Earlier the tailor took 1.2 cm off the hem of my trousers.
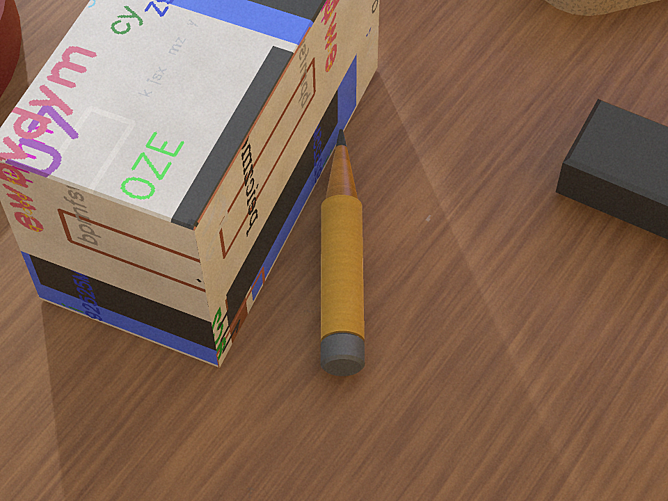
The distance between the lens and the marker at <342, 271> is 38.8 cm.
